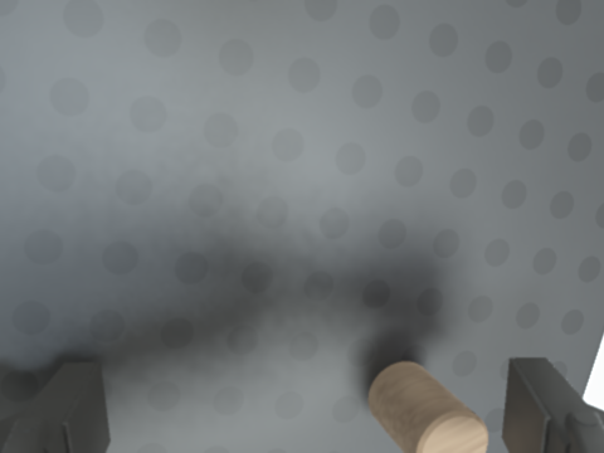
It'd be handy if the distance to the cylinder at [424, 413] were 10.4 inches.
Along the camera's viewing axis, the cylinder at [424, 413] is 7 inches out.
